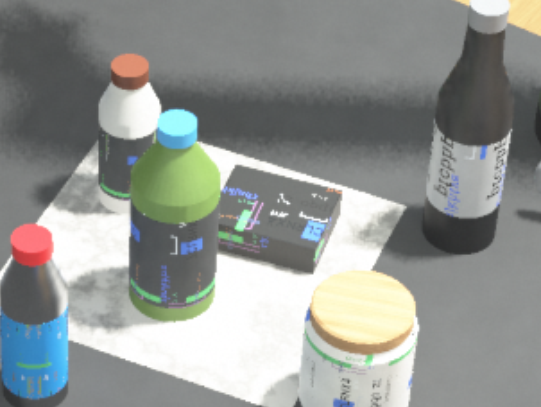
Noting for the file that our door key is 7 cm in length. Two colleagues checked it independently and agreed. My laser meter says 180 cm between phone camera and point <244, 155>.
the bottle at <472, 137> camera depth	165 cm
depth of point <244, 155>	180 cm
